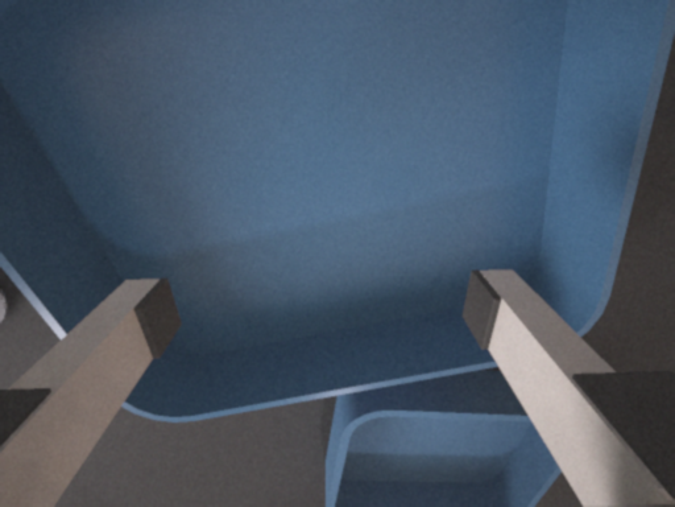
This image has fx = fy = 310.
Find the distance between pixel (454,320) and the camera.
200 millimeters
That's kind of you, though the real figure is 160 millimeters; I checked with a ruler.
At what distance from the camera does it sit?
160 millimeters
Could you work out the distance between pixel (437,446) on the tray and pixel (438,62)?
237 millimeters
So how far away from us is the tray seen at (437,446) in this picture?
224 millimeters
